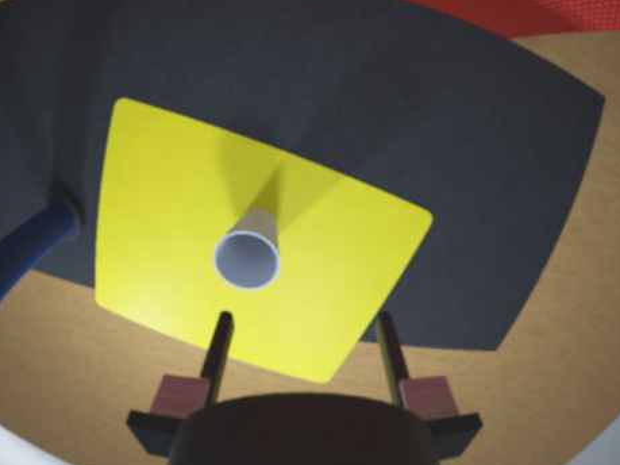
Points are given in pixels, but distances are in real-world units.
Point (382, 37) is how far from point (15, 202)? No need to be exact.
73 centimeters

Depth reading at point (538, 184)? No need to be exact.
46 centimeters

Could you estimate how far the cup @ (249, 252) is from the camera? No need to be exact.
48 centimeters

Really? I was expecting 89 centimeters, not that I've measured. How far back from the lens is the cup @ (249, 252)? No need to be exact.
48 centimeters

